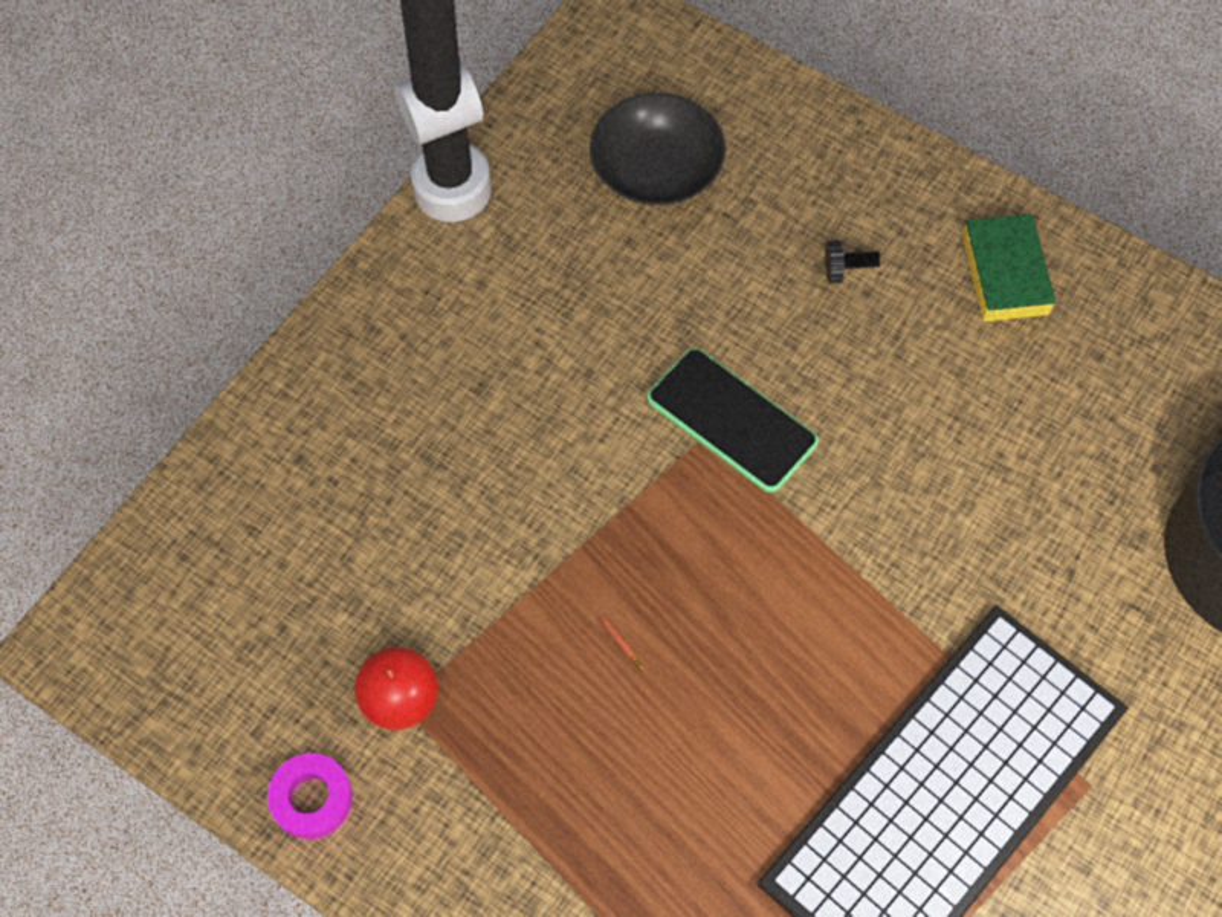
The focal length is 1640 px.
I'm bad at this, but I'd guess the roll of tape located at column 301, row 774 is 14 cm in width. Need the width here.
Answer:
My estimate is 6 cm.
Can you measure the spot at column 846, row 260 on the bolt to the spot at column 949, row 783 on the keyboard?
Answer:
Just about 47 cm.
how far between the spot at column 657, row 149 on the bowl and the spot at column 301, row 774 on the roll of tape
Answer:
Roughly 66 cm.
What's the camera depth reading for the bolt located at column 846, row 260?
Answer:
It's 147 cm away.
